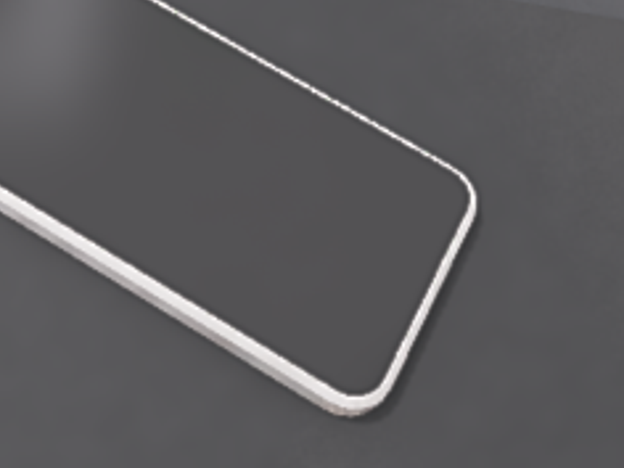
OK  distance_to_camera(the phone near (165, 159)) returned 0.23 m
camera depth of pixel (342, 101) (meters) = 0.261
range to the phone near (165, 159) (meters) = 0.23
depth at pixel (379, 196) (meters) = 0.24
